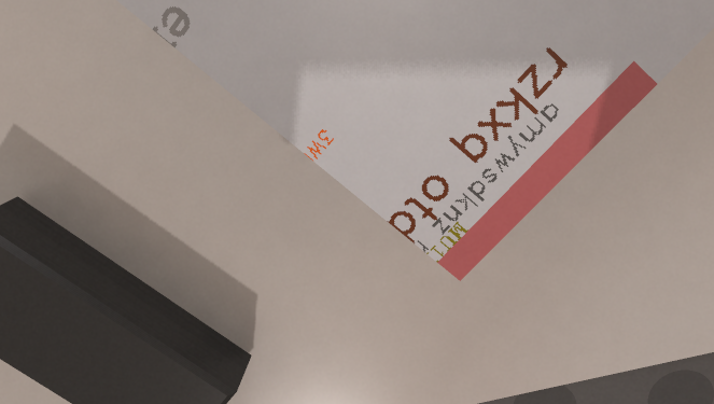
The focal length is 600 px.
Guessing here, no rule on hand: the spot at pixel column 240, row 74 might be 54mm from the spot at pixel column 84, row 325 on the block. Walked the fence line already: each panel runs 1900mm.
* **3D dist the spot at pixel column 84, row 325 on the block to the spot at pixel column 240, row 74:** 61mm.
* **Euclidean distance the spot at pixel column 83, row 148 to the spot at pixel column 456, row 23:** 79mm.
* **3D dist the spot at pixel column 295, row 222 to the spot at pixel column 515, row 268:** 46mm.
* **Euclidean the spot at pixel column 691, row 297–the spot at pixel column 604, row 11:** 72mm.
